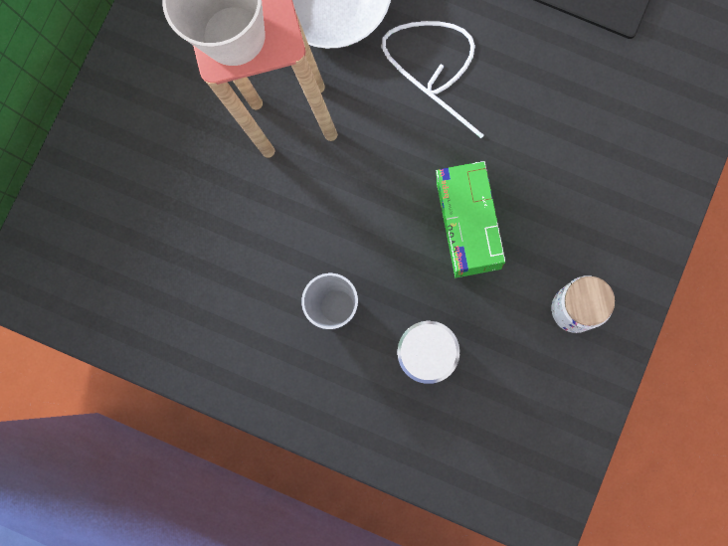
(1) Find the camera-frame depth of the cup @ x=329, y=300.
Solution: About 122 cm
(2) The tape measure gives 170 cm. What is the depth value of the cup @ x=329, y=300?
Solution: 170 cm
